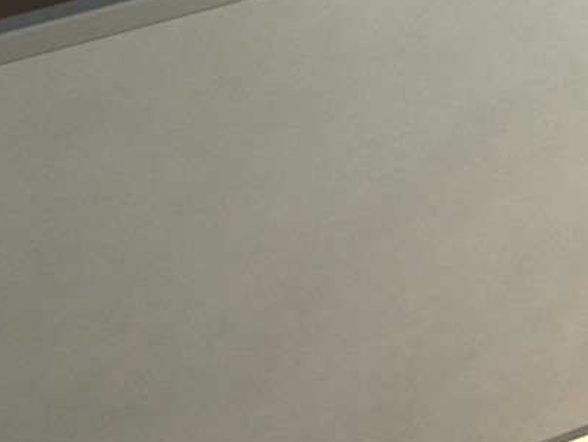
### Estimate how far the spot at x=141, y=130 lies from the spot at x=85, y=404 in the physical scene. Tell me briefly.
Straight line: 12.2 centimeters.

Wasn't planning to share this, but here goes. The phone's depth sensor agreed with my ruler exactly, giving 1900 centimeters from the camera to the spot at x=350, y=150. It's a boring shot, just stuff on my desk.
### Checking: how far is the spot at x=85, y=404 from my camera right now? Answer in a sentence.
It's 52.4 centimeters away.

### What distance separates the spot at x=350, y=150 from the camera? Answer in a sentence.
That 1900 centimeters doesn't fit this picture. I'd estimate 49.2 centimeters.

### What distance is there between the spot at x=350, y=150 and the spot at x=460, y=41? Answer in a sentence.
They're about 4.9 centimeters apart.

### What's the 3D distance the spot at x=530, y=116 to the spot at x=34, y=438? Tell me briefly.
Just about 20.2 centimeters.

